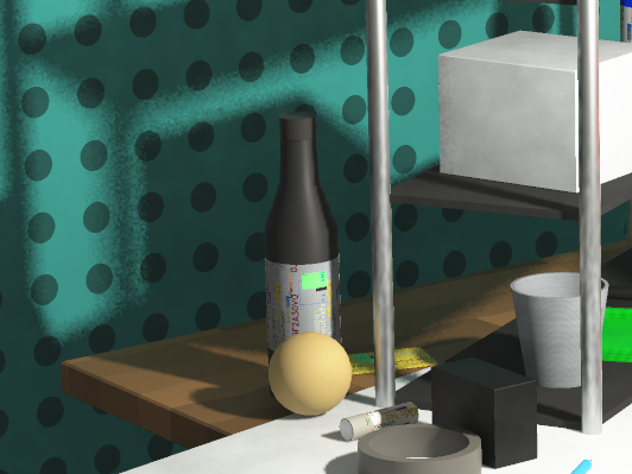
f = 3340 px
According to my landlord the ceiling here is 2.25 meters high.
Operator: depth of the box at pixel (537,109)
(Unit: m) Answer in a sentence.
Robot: In camera coordinates, the box at pixel (537,109) has a depth of 2.64 meters.
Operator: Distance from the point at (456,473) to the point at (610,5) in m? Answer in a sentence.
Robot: The Euclidean distance from the point at (610,5) to the point at (456,473) measures 0.93 meters.
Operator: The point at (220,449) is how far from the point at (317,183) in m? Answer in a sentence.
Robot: The 3D distance between the point at (317,183) and the point at (220,449) comes to 0.24 meters.
